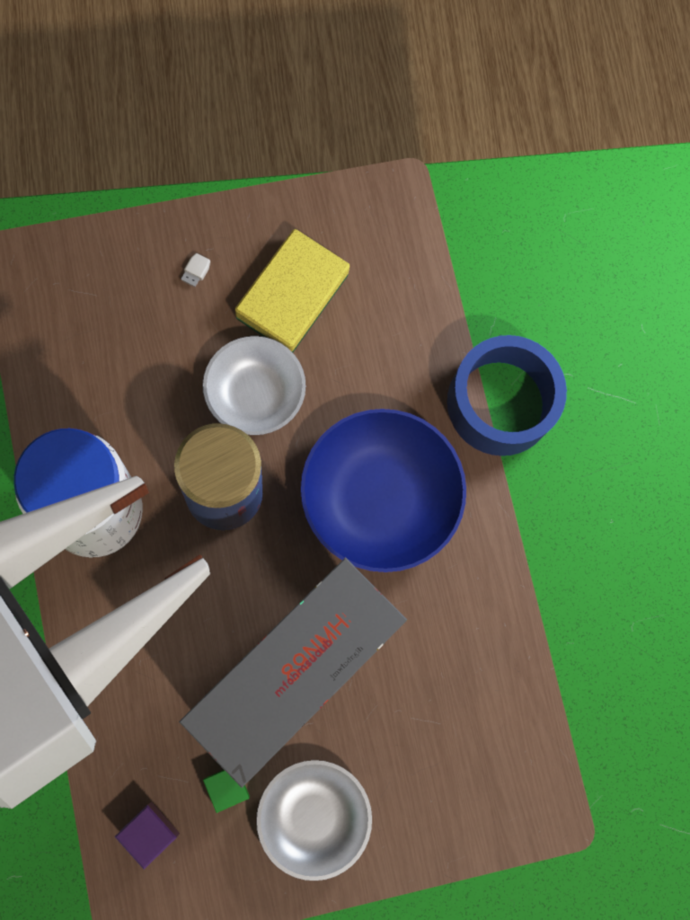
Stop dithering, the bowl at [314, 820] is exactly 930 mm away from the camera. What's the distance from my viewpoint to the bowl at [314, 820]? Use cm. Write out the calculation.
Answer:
Depth = 93.0 cm (given)
Answer: 93.0 cm
